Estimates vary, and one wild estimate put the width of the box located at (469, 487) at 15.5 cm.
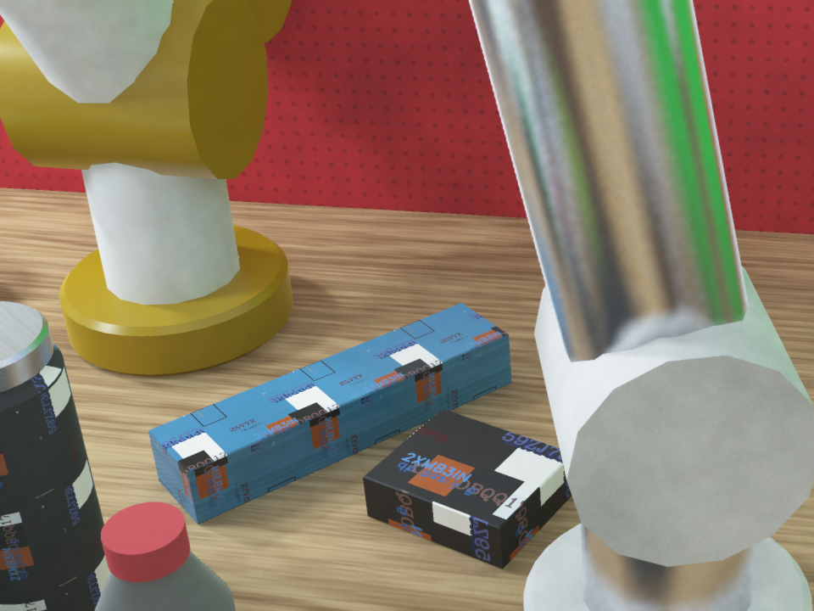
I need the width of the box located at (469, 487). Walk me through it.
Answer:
Distance ≈ 73.4 cm
Endpoints: (390, 453), (551, 517)
Apparent size = √((551 - 390)² + (517 - 453)²) = 173 px
Focal length ≈ 1430 px
Actual size = distance · apparent size / focal length = 73.4 · 173 / 1430 = 8.9 cm
